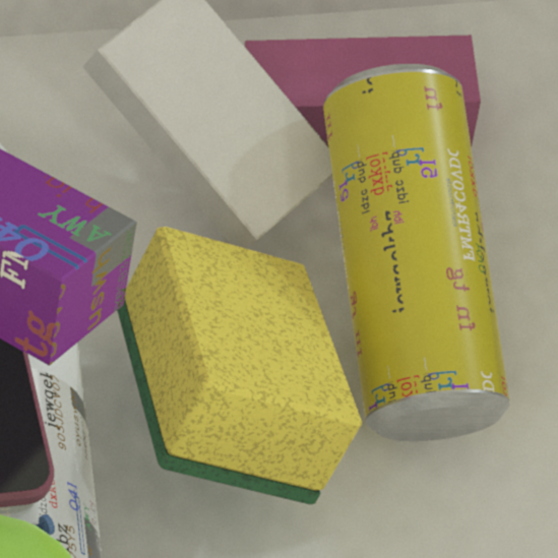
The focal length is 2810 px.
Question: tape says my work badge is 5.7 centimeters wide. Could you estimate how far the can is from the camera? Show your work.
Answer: True span ≈ 5.2 cm
Edges: (344, 263), (485, 241)
Apparent span = √((485 - 344)² + (263 - 241)²) = 143 px
Depth = focal length × true span / apparent span = 2810 × 5.2 / 143 = 102.2 cm
